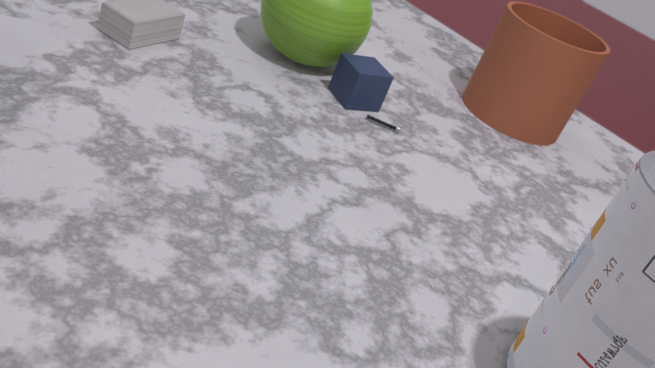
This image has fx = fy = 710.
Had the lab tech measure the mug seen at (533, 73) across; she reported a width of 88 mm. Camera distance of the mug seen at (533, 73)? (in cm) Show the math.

Actual span = 8.8 cm, as given
Edge pixels: (484, 50), (580, 98)
Apparent span = √((580 - 484)² + (98 - 50)²) = 107 px
Depth = focal length · actual span / apparent span = 710 · 8.8 / 107 = 58.4 cm
